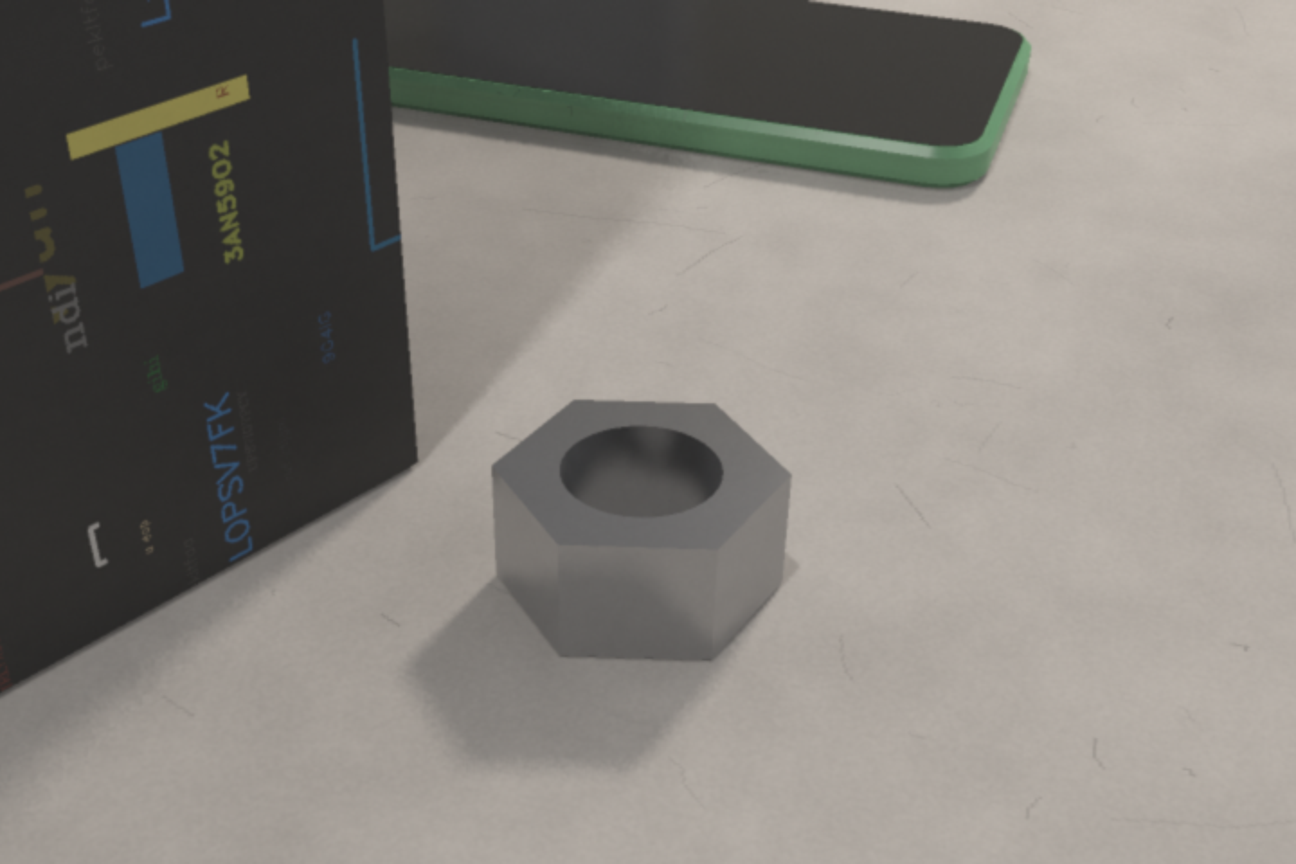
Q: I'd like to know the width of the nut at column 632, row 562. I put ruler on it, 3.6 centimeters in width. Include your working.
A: Physical span ~ 3.6 cm (given)
No estimate is needed, so the answer is 3.6 cm.
